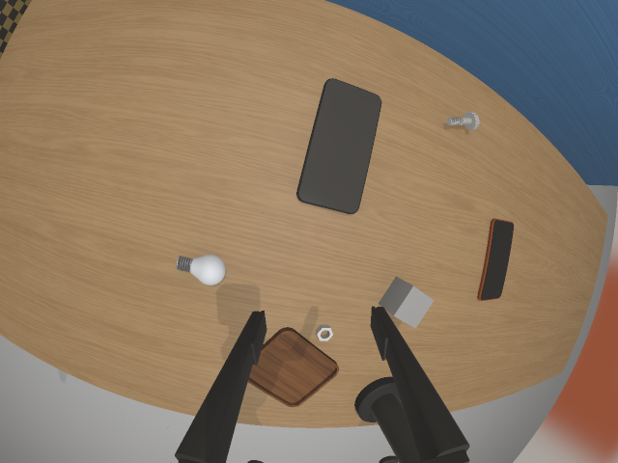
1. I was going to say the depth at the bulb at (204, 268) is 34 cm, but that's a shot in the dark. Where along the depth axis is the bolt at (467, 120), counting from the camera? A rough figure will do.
The depth is 32 cm.
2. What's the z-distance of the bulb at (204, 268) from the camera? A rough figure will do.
The camera is 26 cm from the bulb at (204, 268).
